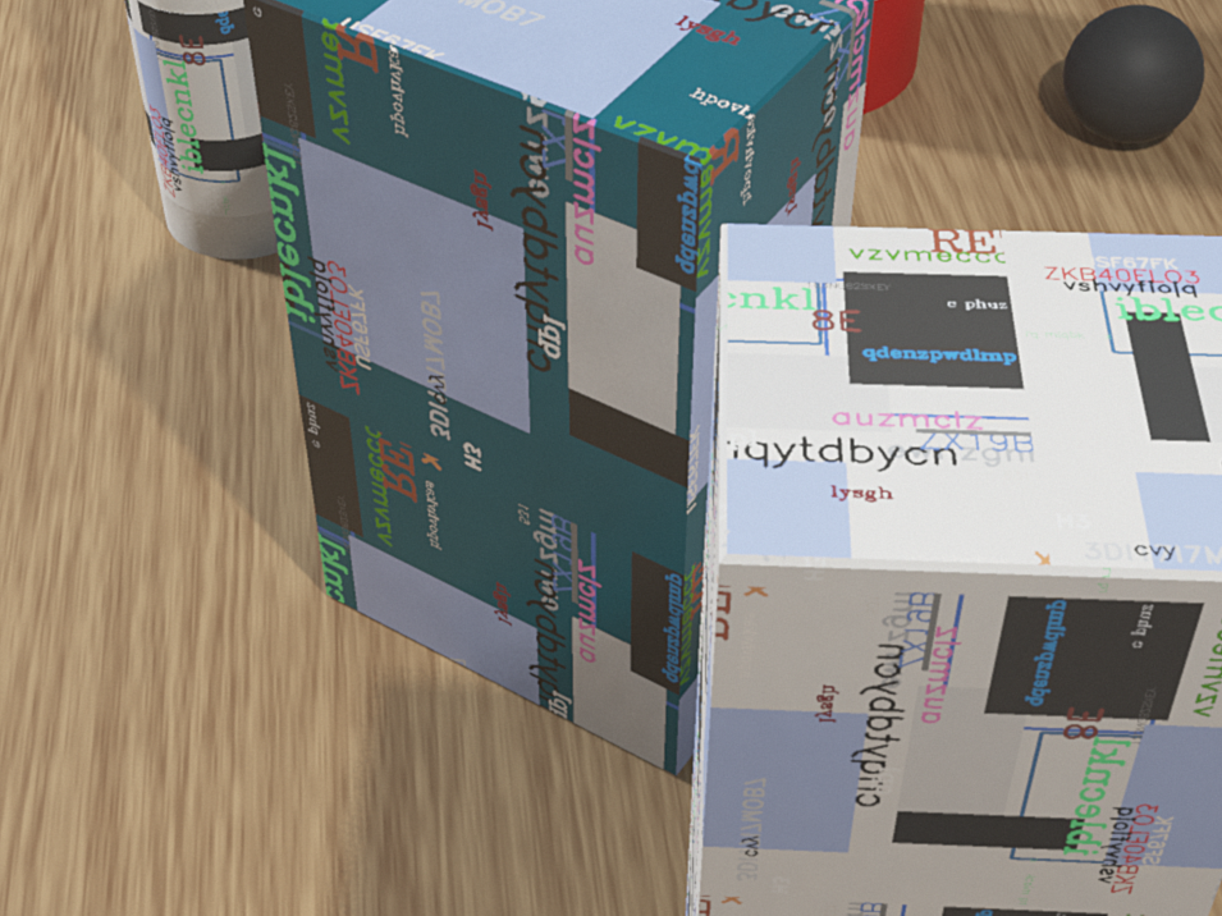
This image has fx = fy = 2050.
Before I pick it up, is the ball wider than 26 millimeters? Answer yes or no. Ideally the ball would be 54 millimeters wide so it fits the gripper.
Yes.
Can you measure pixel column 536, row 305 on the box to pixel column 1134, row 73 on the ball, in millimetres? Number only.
275
